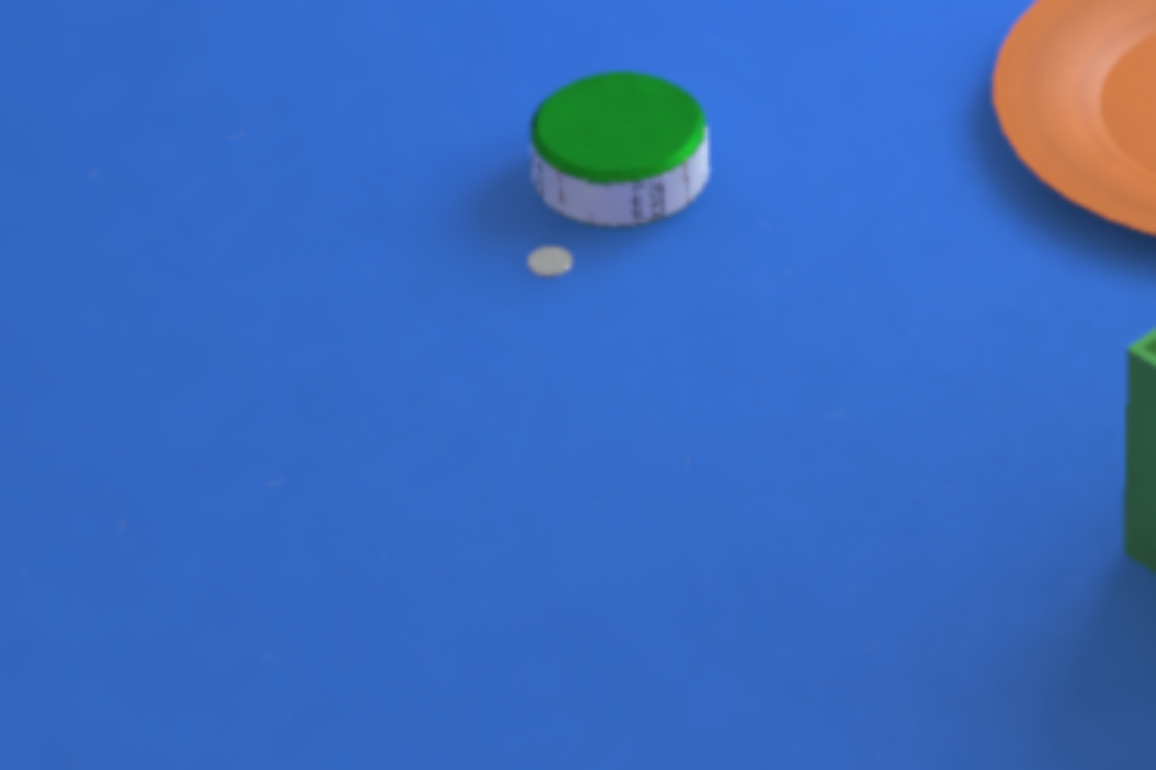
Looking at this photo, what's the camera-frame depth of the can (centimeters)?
about 257cm
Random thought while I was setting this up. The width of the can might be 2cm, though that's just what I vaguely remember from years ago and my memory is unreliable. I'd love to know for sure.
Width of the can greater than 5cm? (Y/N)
Y
